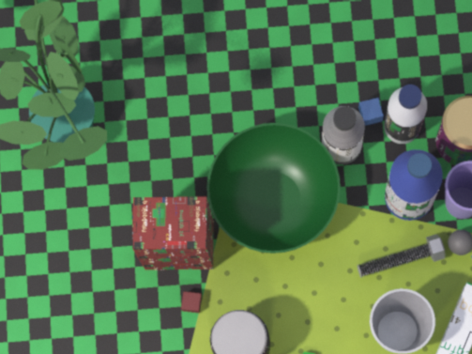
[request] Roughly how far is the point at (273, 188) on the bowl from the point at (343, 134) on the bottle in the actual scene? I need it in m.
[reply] Roughly 0.16 meters.
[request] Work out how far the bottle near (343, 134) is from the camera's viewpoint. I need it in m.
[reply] Looks like 2.03 meters.
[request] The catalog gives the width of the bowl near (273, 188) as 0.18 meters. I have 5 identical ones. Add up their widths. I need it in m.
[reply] It works out to 0.9 meters.
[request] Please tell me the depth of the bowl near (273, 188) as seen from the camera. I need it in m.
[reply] 2.18 meters from the camera.
